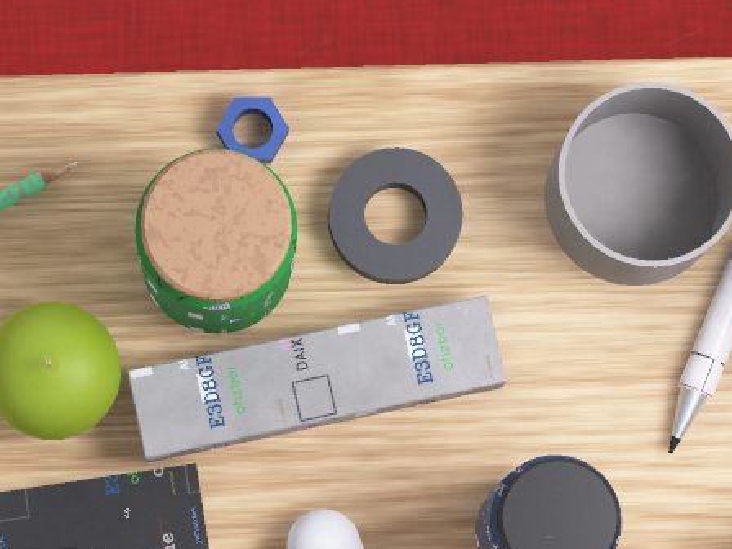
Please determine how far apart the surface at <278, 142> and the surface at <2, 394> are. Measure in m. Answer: 0.19
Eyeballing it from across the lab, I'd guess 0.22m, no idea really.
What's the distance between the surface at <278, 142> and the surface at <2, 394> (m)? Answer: 0.19
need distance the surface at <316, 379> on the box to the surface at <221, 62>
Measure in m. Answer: 0.84
